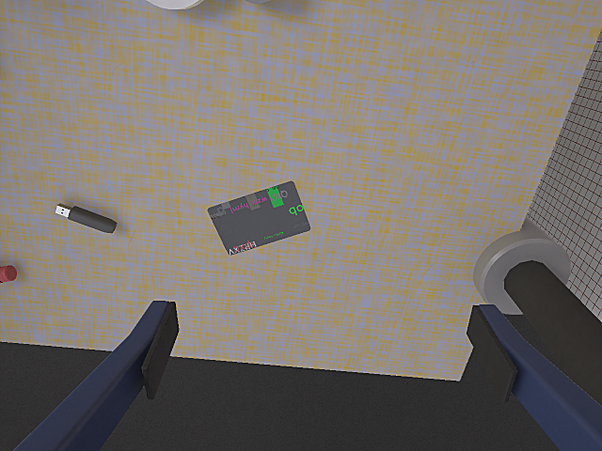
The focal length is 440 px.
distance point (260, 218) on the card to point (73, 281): 20 cm
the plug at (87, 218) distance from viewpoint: 40 cm
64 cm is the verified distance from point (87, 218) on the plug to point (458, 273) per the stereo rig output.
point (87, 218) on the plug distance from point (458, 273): 64 cm
